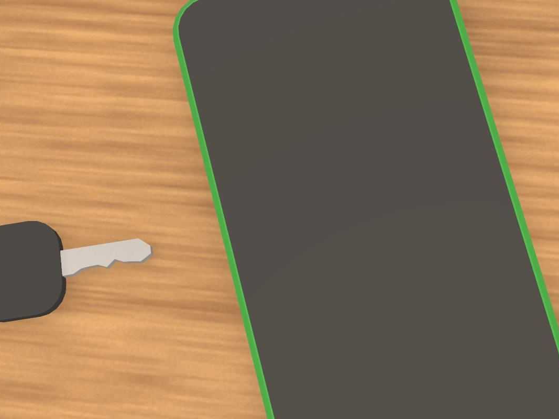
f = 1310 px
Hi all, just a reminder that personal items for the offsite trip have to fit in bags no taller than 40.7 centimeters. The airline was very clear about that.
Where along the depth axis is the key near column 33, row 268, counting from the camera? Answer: 35.2 centimeters
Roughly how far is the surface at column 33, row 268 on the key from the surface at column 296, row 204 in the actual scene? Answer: 7.3 centimeters
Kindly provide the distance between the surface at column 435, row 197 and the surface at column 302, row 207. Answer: 3.4 centimeters
